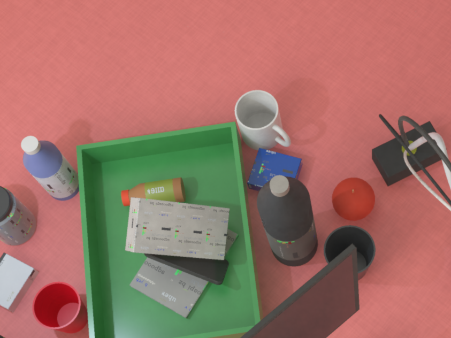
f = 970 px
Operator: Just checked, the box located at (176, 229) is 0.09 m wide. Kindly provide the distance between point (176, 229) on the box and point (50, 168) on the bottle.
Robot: Roughly 0.25 m
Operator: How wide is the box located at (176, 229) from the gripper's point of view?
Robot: 0.09 m
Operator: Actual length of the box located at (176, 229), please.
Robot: Roughly 0.17 m
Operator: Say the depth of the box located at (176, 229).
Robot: Roughly 1.66 m
